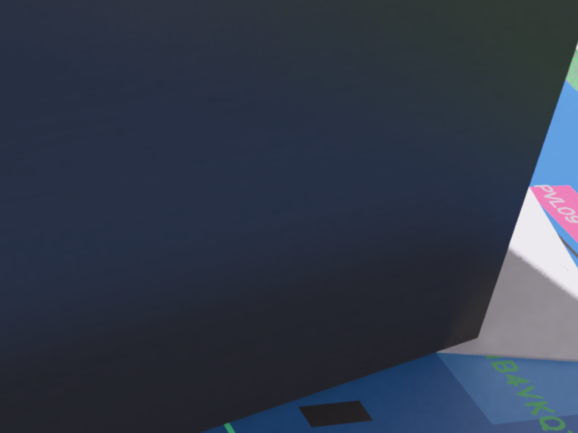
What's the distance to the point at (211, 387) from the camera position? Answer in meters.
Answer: 0.371
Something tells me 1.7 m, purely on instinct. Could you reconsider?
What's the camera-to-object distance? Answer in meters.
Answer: 0.371
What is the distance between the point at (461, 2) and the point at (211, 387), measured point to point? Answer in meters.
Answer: 0.103
